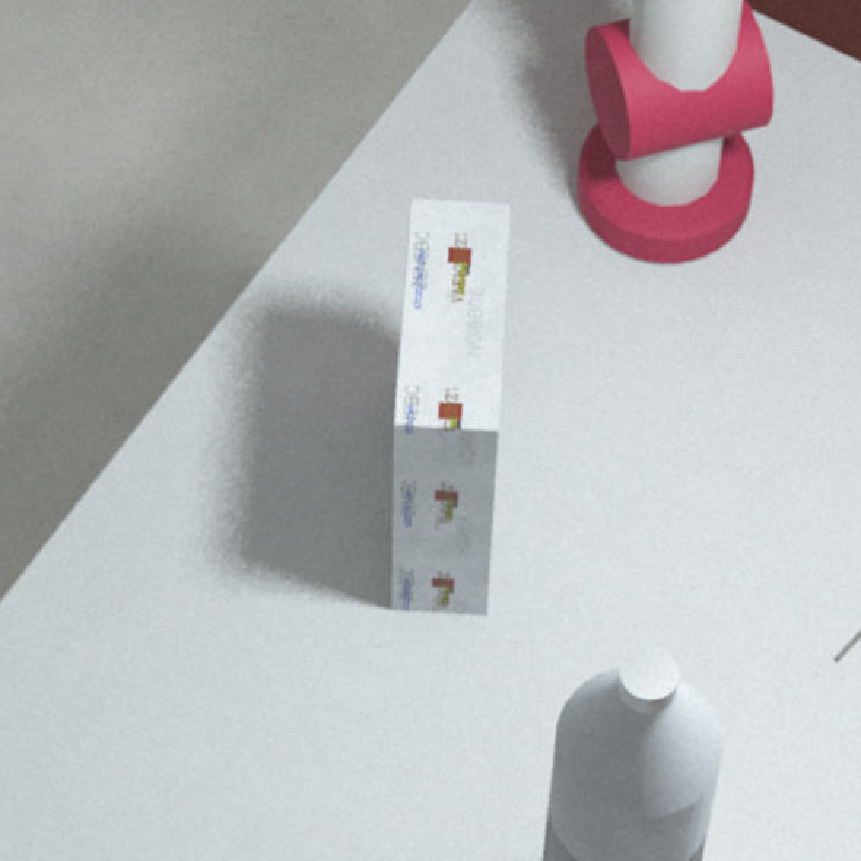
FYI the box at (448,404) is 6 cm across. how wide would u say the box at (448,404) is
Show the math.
True size = 6.0 cm (from the question)
There's nothing to calculate: the width is 6.0 cm.
